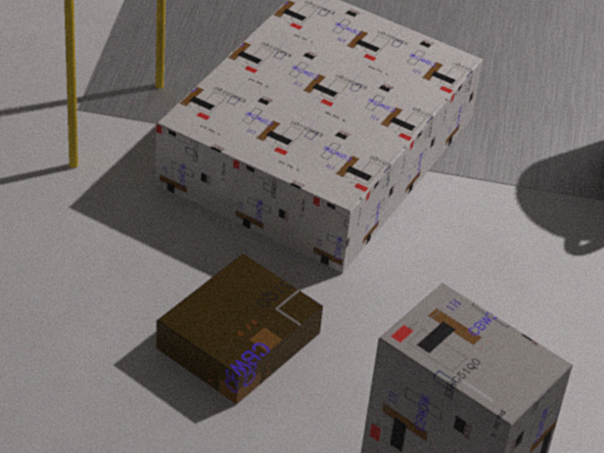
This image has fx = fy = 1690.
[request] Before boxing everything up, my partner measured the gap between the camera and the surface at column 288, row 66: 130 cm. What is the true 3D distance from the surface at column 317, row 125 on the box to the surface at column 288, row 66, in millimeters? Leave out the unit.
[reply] 72
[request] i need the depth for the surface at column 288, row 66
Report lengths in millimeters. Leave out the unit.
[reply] 1300
